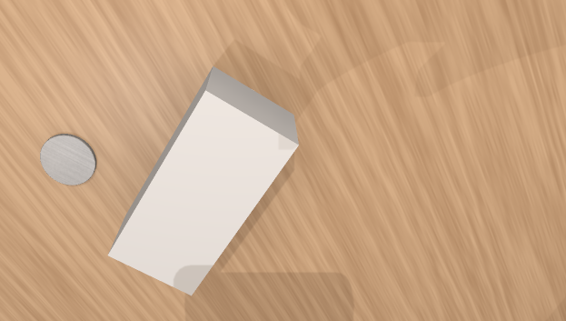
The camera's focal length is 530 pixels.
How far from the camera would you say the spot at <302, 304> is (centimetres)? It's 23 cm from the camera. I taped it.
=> 23 cm
